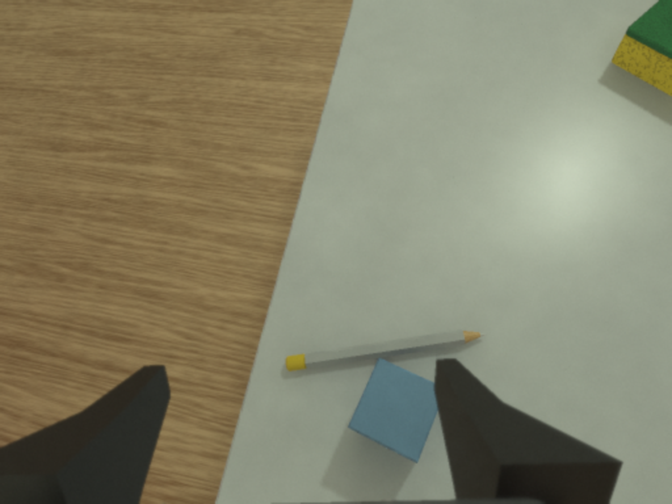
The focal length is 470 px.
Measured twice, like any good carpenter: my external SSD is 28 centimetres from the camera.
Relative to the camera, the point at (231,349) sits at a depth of 118.4 centimetres.
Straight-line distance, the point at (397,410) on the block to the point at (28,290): 142 centimetres.
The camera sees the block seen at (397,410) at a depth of 25.2 centimetres.
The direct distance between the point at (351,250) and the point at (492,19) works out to 25.2 centimetres.
